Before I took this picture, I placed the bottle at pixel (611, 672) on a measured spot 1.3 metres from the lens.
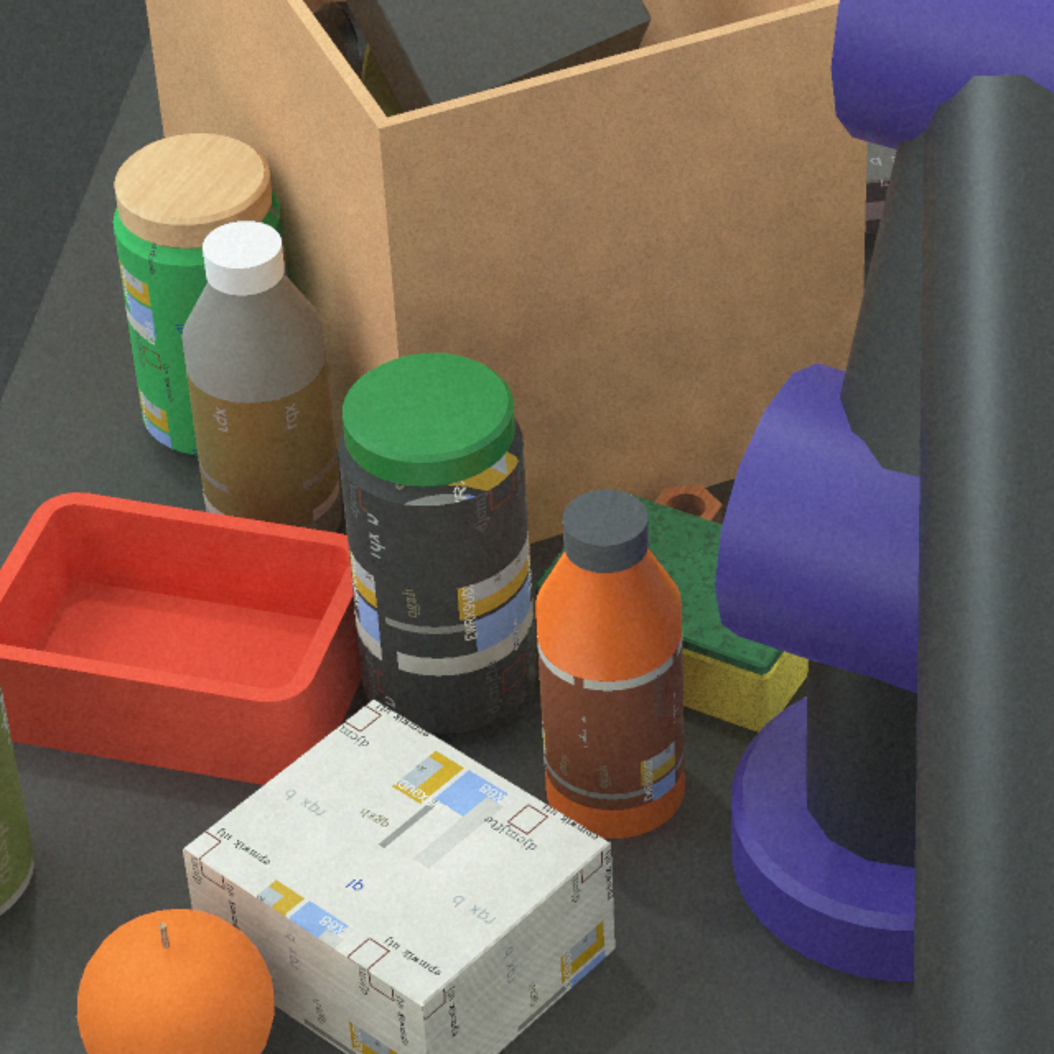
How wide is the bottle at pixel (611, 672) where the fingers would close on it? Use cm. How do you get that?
Depth ~ 130.0 cm (from the question)
Endpoints: (539, 665), (682, 661)
Apparent span = sqrt((682 - 539)**2 + (665 - 661)**2) = 143 px
Focal length ~ 3510 px
Actual span = depth * apparent span / focal length = 130.0 * 143 / 3510 = 5.3 cm
